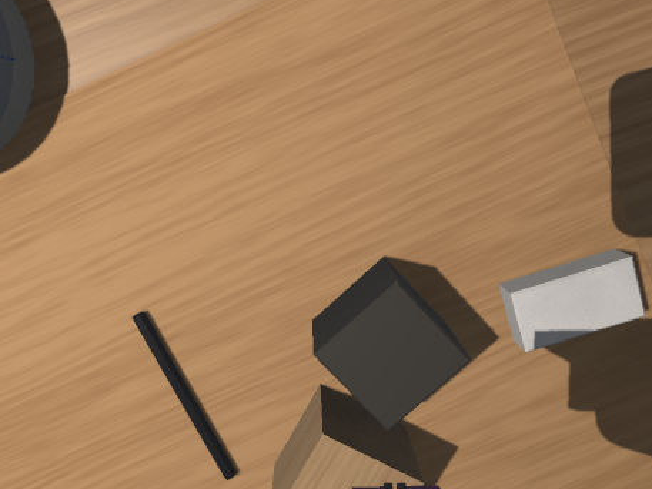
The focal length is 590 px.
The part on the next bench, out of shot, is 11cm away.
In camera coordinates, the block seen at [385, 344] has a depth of 20.2cm.
